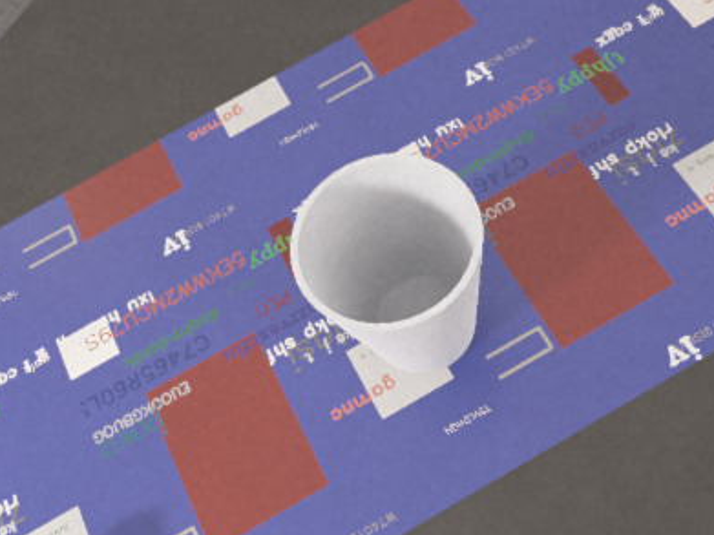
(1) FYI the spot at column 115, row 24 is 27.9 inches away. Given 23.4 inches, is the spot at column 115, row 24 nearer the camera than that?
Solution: no
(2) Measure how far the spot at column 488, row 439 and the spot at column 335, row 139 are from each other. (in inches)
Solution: 10.5
